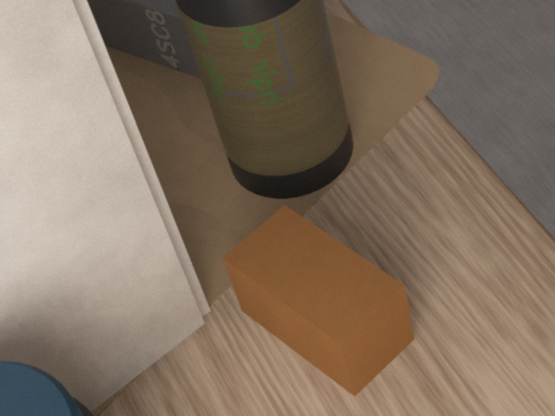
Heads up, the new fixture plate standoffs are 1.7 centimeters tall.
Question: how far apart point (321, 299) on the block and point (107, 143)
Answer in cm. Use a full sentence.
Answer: Measured point to point, point (321, 299) on the block and point (107, 143) are 9.9 cm apart.

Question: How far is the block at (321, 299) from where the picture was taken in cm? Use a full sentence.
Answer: The block at (321, 299) sits 45.3 cm from the camera.

